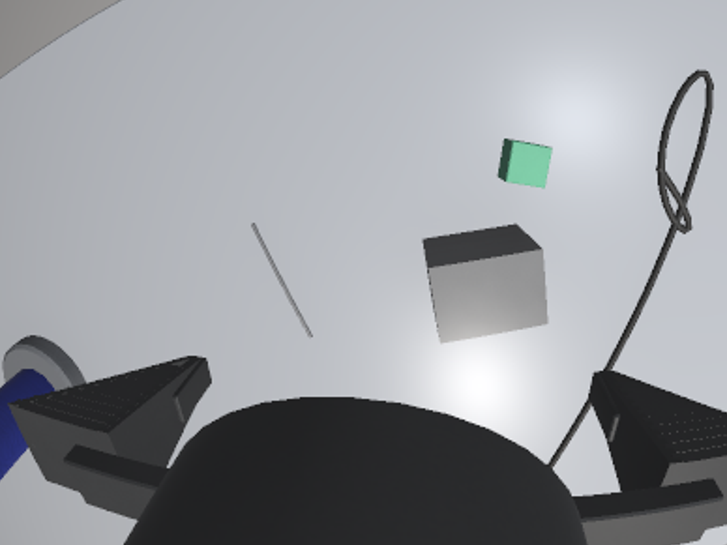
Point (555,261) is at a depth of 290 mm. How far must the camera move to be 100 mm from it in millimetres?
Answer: It works out to 190 mm.
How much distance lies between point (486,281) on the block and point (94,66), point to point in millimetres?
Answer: Straight line: 286 mm.
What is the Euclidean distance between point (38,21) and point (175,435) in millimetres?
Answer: Straight line: 1467 mm.
